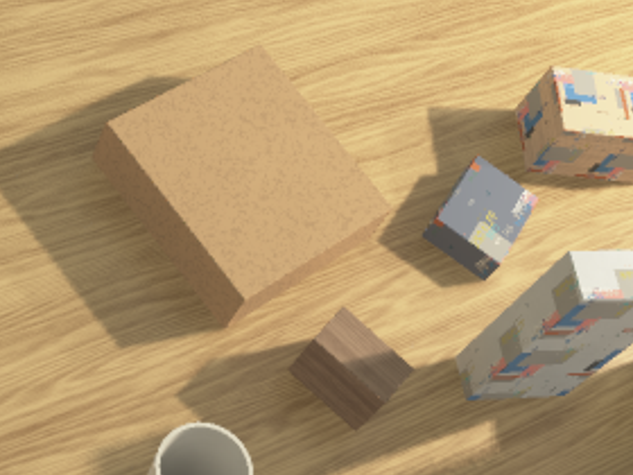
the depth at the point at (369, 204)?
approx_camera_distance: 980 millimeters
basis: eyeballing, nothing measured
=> 1150 millimeters.
